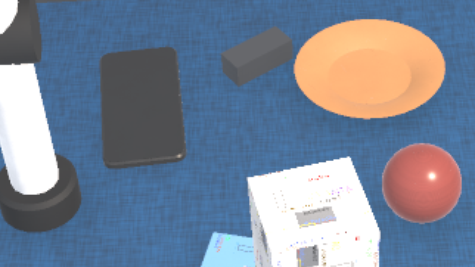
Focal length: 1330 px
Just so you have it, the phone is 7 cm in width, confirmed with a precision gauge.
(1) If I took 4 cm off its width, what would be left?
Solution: 3 cm
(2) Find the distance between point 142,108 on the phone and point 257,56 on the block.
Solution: about 12 cm
